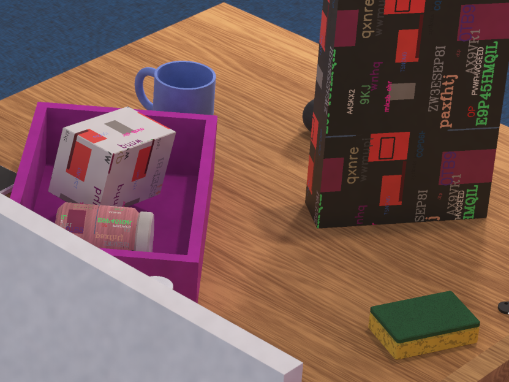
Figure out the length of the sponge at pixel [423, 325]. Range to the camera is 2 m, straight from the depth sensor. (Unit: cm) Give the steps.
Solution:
Depth ≈ 200.0 cm, as given
Opposite edges: (374, 335), (473, 315)
Span in the image = √((473 - 374)² + (335 - 315)²) = 101 px
Focal length ≈ 2070 px
True span = depth · span in the image / focal length = 200.0 · 101 / 2070 = 9.8 cm
